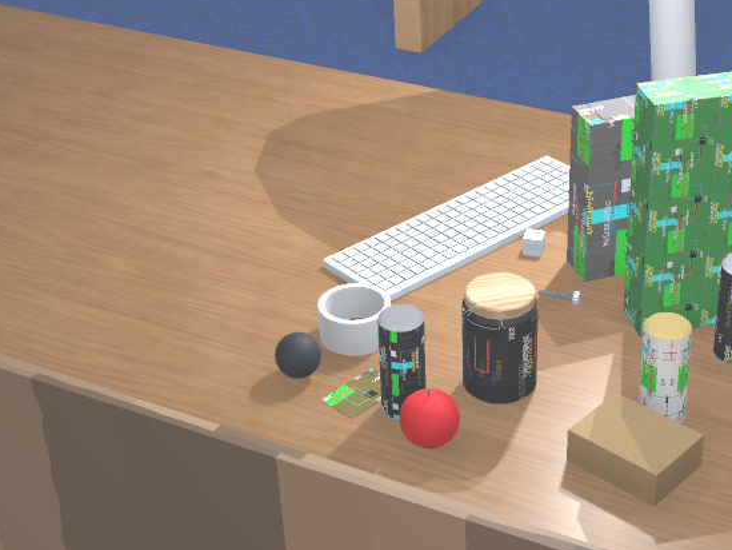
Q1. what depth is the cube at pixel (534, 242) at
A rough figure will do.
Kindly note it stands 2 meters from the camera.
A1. 2 meters, going by the figure you gave.

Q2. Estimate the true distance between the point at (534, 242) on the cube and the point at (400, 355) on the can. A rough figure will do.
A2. 0.4 meters

